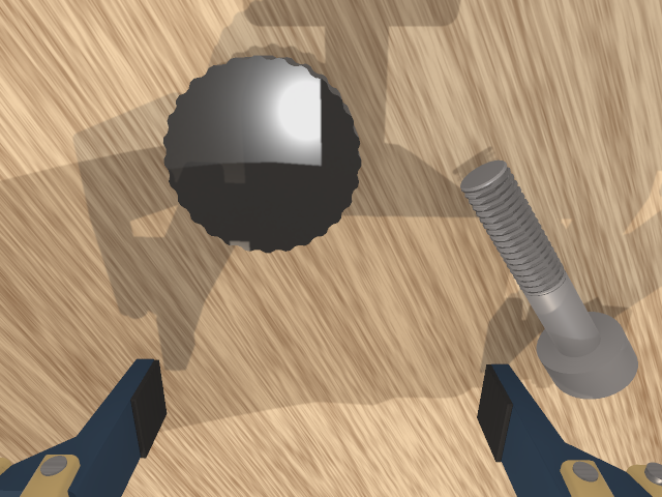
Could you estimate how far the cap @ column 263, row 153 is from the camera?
Looks like 9.3 cm.
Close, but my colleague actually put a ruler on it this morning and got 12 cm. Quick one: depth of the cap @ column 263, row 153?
Based on your figure, 12 cm.
